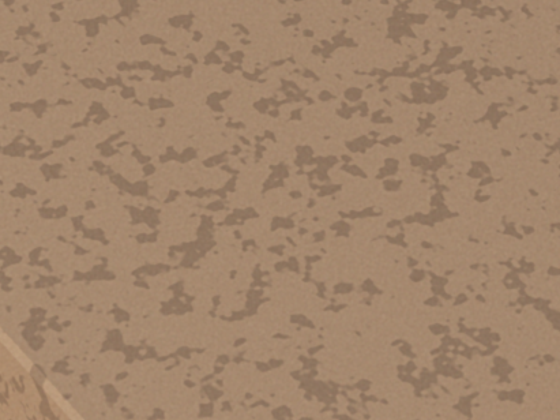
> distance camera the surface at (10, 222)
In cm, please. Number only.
47.6
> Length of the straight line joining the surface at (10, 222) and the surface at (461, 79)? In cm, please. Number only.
5.8
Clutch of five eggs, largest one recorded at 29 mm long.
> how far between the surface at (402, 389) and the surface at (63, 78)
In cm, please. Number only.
6.3
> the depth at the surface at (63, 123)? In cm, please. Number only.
48.7
